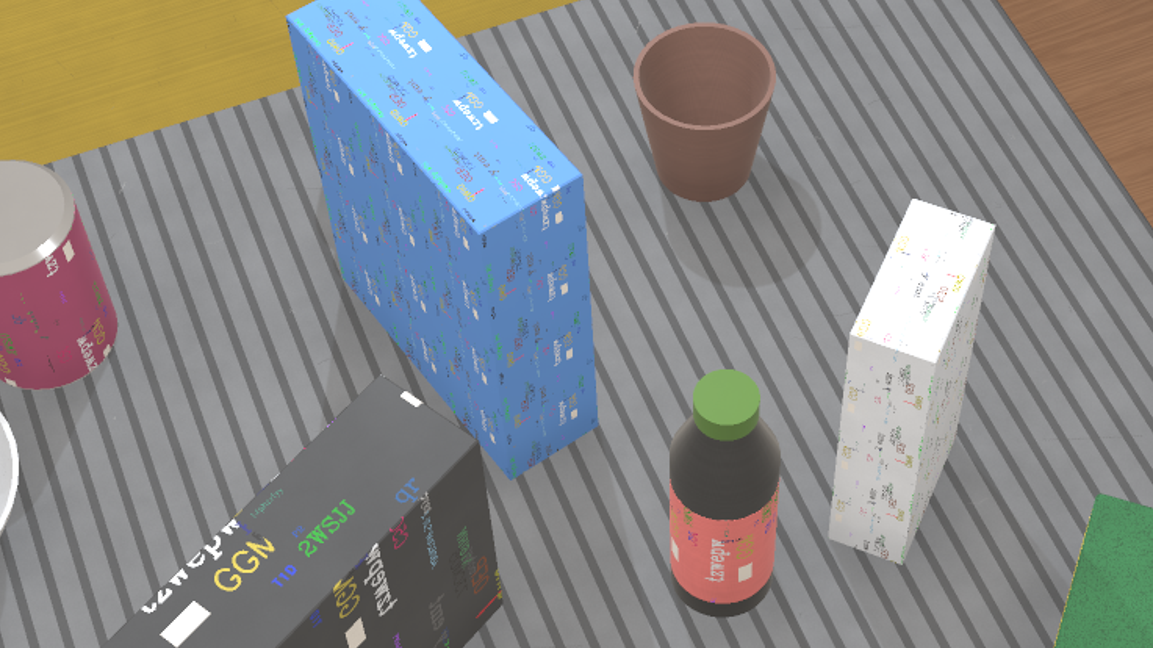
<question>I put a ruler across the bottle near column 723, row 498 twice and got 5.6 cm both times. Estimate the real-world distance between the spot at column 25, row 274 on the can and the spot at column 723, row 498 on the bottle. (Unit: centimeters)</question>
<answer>41.5 cm</answer>
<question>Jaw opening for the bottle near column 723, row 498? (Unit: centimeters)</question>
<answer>5.6 cm</answer>
